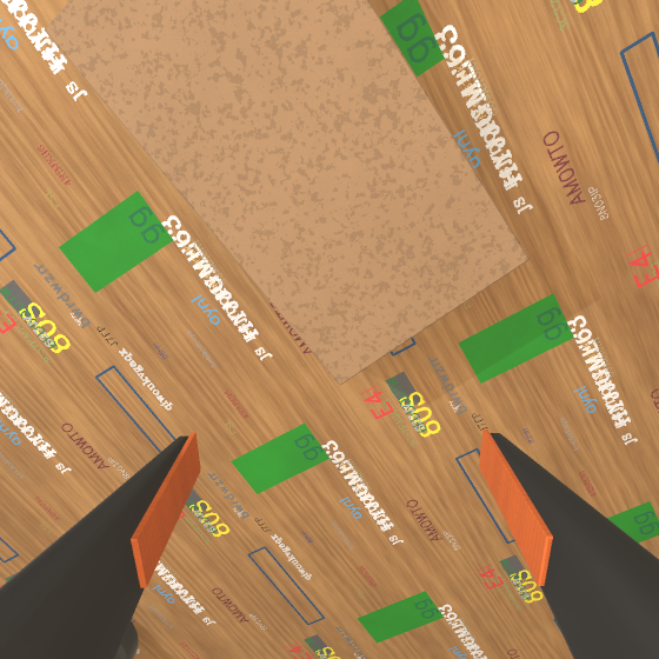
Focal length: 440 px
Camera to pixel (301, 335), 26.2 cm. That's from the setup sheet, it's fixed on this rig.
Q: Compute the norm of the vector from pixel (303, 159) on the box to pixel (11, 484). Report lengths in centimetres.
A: ~35.8 centimeters
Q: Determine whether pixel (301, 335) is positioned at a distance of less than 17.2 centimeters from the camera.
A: no
